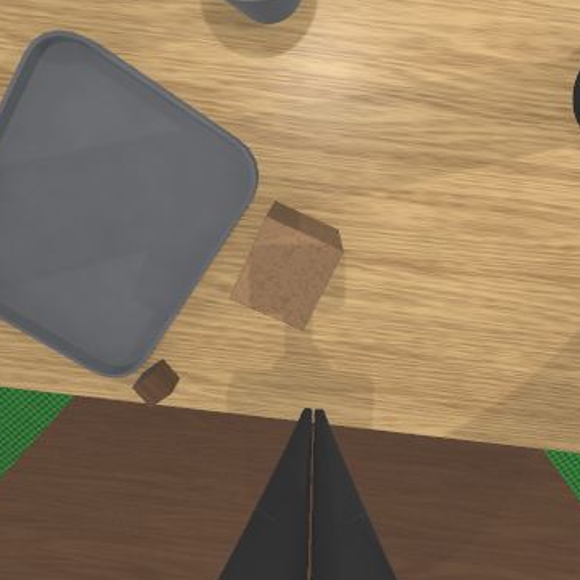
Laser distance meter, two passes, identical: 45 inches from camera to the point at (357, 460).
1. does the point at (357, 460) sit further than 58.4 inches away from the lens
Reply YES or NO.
NO
